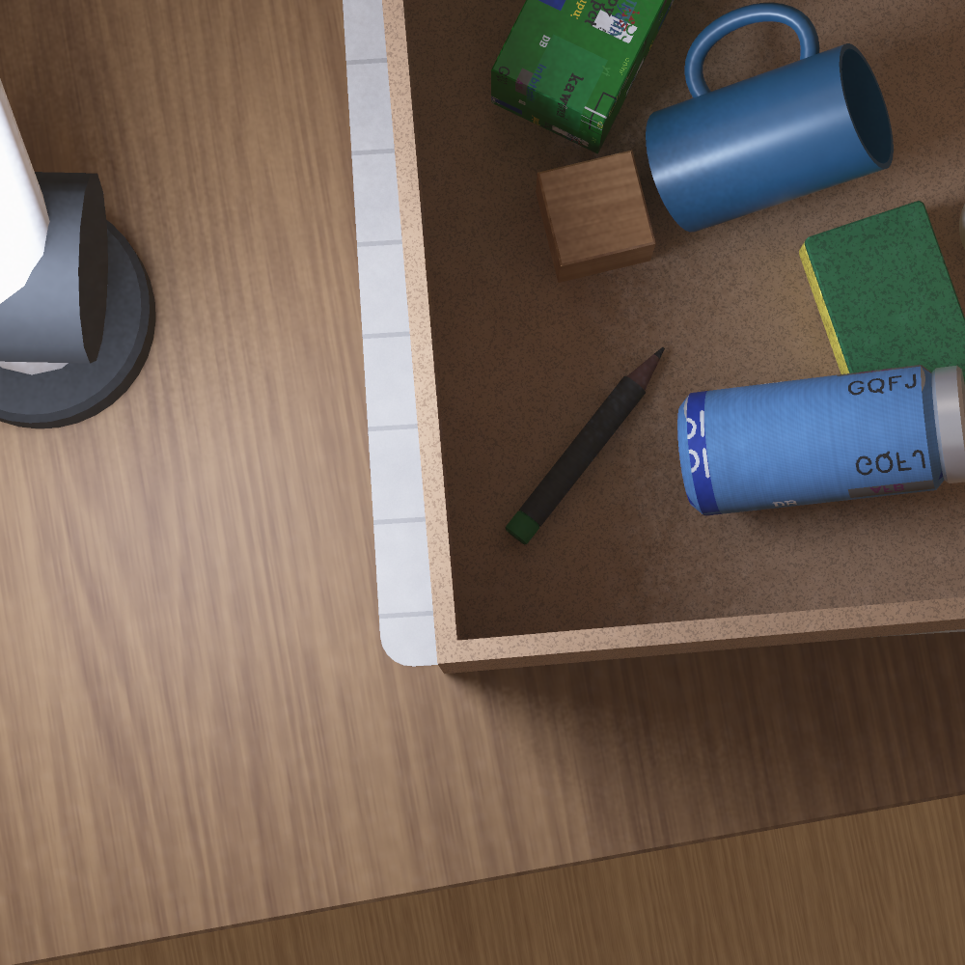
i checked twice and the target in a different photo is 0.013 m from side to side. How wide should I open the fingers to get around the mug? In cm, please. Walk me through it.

Depth ≈ 140.2 cm
Edges: (646, 143), (870, 69)
Apparent span = sqrt((870 - 646)^2 + (143 - 69)^2) = 236 px
Focal length ≈ 2650 px
Real span = depth * apparent span / focal length = 140.2 * 236 / 2650 = 12.5 cm
